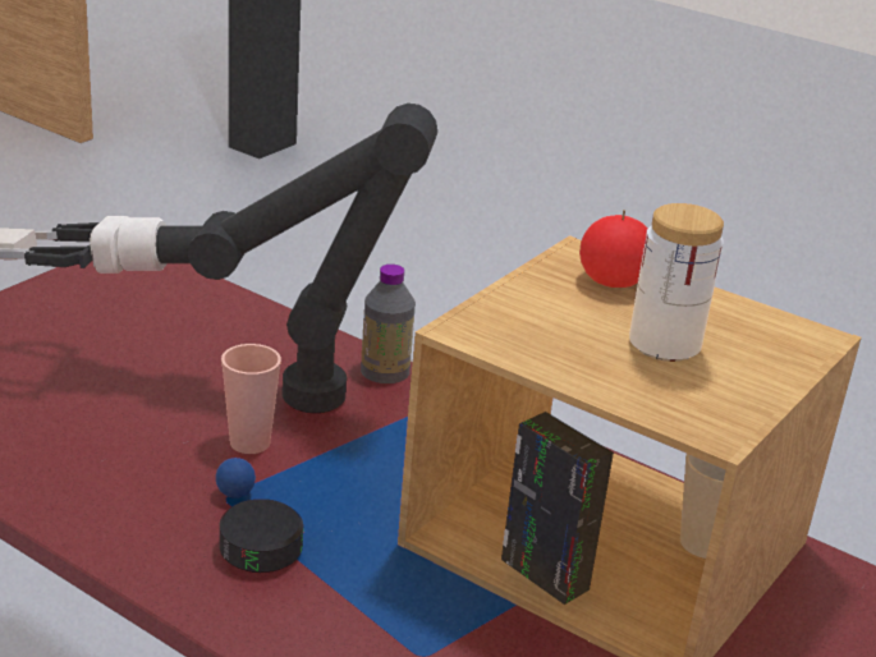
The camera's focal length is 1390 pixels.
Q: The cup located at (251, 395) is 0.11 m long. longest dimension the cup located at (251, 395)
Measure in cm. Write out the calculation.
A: Physical size = 11.0 cm (given)
No estimate is needed, so the answer is 11.0 cm.
